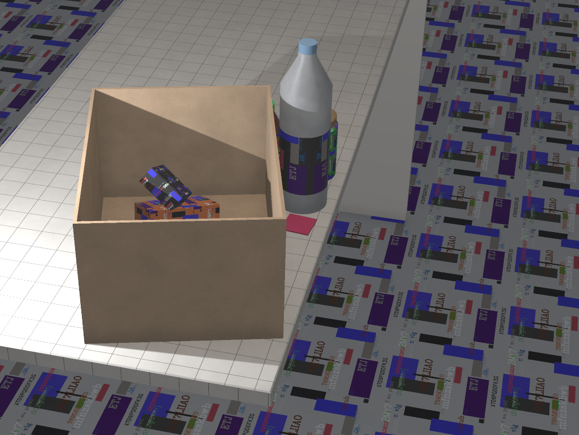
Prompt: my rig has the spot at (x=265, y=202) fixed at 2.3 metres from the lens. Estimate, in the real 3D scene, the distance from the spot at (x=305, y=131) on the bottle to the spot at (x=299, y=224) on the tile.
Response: 0.19 metres

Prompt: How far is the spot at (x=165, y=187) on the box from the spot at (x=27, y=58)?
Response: 3.27 metres

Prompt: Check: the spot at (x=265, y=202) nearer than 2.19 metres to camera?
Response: No

